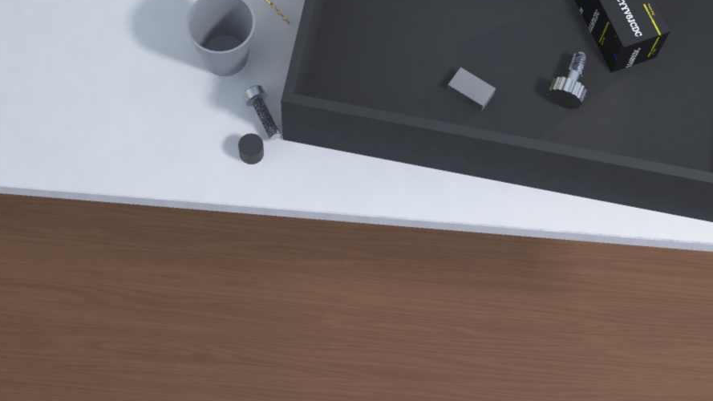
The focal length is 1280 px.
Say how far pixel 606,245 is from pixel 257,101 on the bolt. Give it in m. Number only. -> 1.06
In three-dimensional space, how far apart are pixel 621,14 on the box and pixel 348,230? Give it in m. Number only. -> 0.95
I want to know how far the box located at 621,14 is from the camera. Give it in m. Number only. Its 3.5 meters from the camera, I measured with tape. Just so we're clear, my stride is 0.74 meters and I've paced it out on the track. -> 3.5
